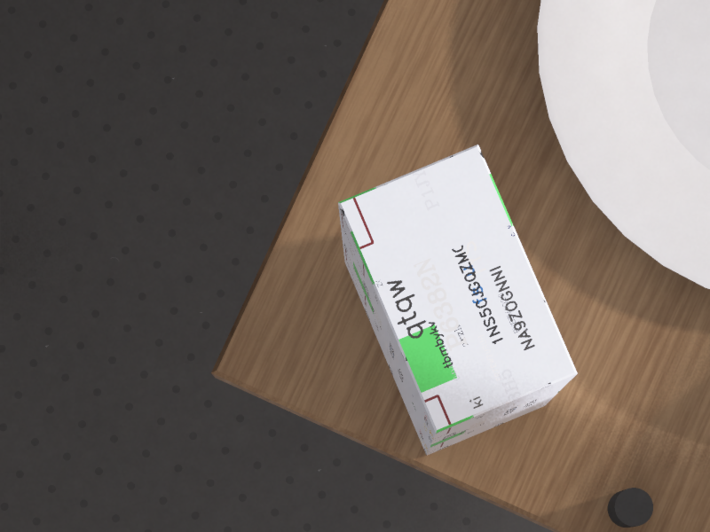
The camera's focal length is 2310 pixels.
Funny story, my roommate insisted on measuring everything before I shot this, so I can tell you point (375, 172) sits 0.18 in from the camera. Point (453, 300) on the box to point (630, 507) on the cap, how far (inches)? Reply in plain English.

approx 6.8 in

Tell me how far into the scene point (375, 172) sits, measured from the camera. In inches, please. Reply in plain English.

It looks closer to 39.8 in, so I'd double-check that 0.18 in.

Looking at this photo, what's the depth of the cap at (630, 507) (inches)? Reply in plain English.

Its depth is about 37.8 in.

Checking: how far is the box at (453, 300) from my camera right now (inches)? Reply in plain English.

32.9 in.

